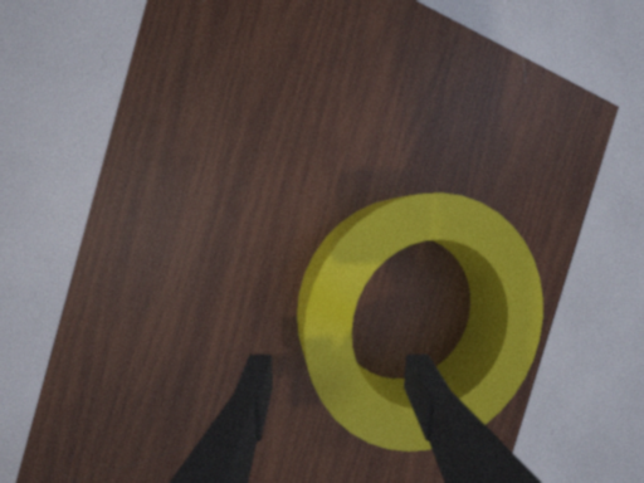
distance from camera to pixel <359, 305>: 140 mm.
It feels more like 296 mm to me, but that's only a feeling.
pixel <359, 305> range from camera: 140 mm.
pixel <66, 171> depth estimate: 111 mm.
